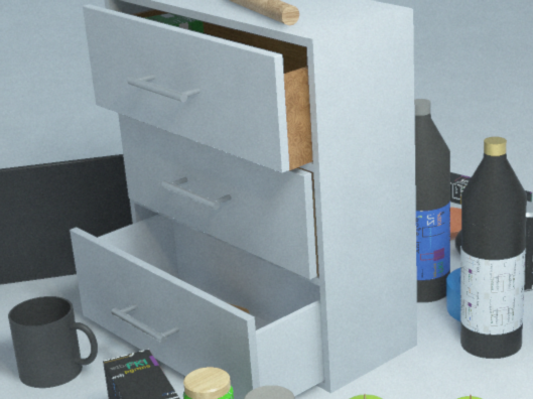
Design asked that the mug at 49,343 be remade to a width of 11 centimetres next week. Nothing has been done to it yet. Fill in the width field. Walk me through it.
Depth ≈ 158.6 cm
Endpoints: (14, 348), (93, 333)
Size in the image = √((93 − 14)² + (348 − 333)²) = 80 px
Focal length ≈ 1150 px
Real size = depth × size in the image / focal length = 158.6 × 80 / 1150 = 11.0 cm
